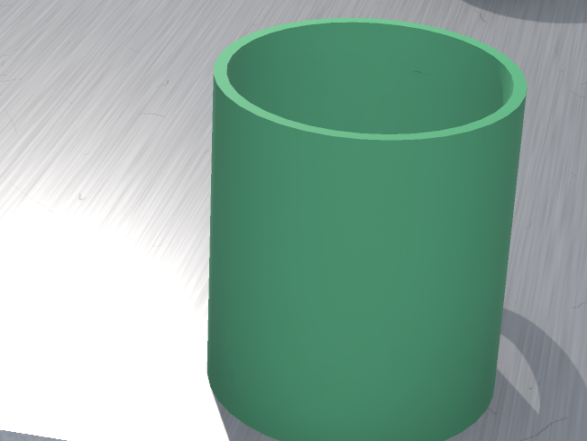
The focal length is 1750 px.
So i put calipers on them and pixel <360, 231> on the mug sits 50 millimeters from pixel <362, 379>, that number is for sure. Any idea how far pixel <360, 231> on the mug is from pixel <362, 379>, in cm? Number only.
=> 5
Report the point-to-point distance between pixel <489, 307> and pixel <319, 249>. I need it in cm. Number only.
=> 6.3
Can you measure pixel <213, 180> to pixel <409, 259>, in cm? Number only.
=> 6.9
